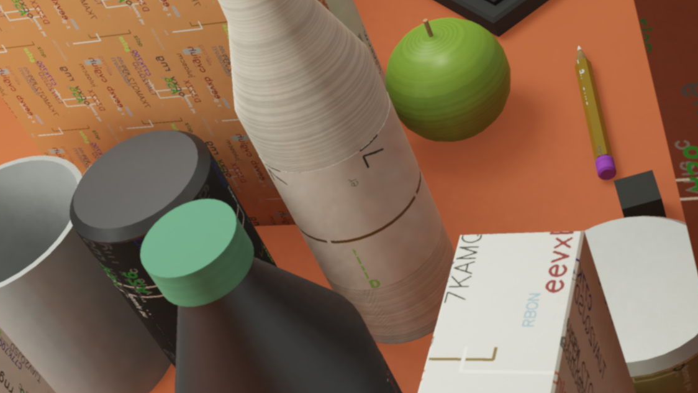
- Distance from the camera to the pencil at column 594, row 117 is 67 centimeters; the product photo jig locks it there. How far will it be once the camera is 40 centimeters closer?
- 27 centimeters
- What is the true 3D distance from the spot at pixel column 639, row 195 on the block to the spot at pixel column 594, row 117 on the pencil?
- 8.3 centimeters
